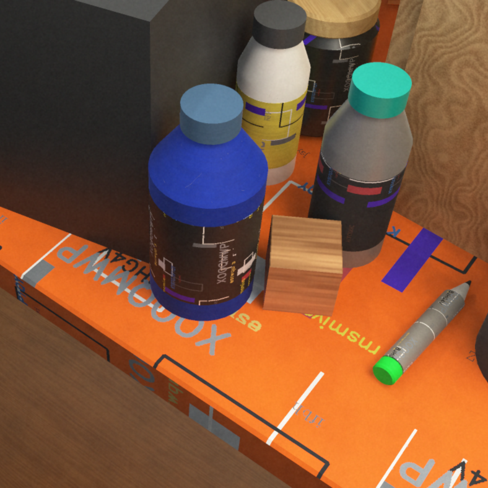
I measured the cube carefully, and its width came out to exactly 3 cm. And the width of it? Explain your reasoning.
True span ~ 3.0 cm (as stated)
There's nothing to calculate: the width is 3.0 cm.
